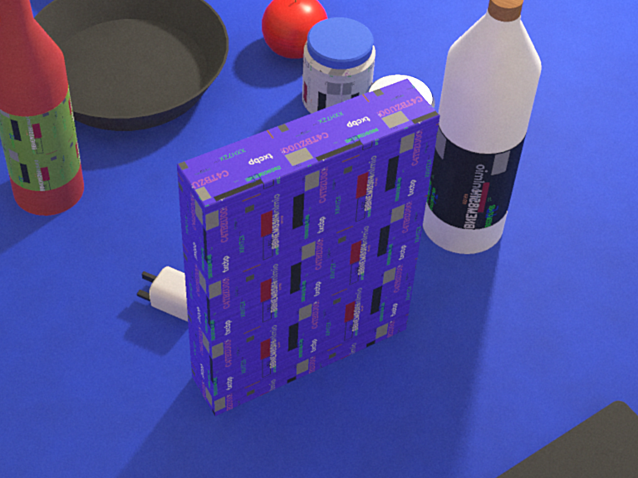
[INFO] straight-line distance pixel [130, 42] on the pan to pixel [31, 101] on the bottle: 32.2 cm
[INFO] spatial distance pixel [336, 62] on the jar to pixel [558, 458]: 48.7 cm
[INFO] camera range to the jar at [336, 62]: 135.1 cm
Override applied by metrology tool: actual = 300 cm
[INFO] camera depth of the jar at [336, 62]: 300 cm
